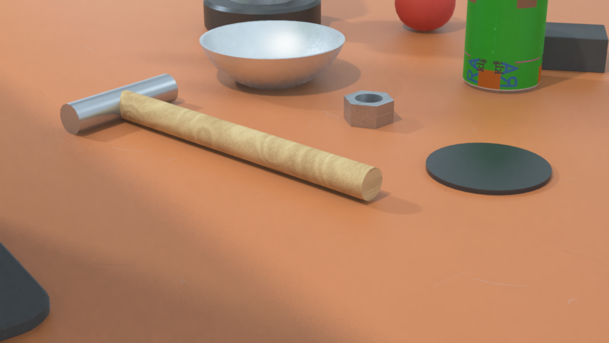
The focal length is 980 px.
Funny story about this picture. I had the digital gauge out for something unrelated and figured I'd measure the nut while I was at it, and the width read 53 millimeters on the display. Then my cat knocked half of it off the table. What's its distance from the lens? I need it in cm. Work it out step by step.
Actual size = 5.3 cm, as given
Endpoints: (343, 108), (393, 110)
Size in pixels = sqrt((393 - 343)^2 + (110 - 108)^2) = 50 px
Distance from the camera = focal length * actual size / size in pixels = 980 * 5.3 / 50 = 103.9 cm
